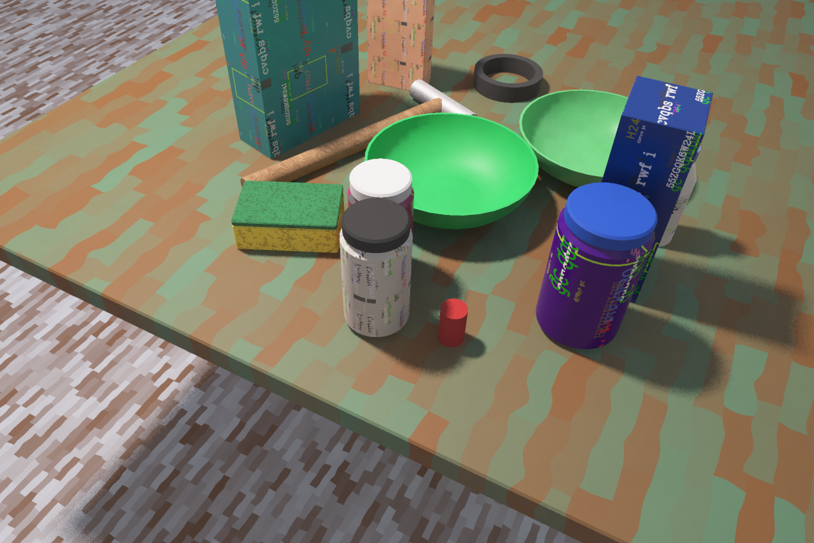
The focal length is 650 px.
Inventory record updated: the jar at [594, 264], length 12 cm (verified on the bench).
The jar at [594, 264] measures 6 cm across.
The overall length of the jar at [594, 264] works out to 12 cm.
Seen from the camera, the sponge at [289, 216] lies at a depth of 53 cm.
